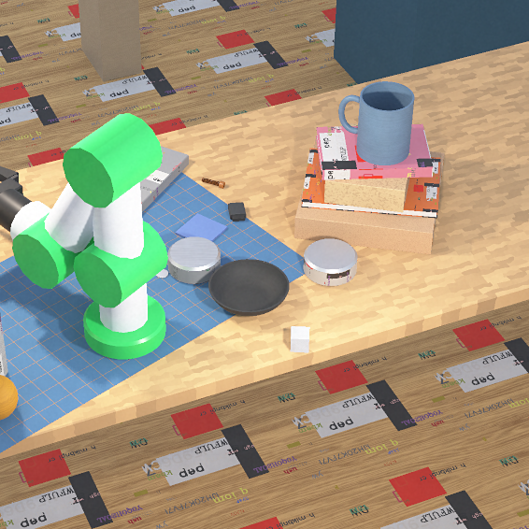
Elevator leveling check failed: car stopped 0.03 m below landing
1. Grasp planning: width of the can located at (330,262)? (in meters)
0.08
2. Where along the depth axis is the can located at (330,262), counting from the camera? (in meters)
2.36
